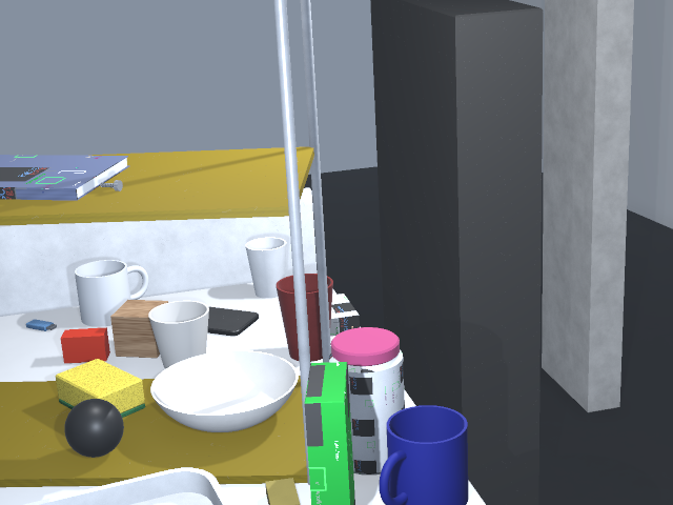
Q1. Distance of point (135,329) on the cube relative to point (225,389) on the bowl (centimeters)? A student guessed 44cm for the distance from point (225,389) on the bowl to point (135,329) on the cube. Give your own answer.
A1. 21.1

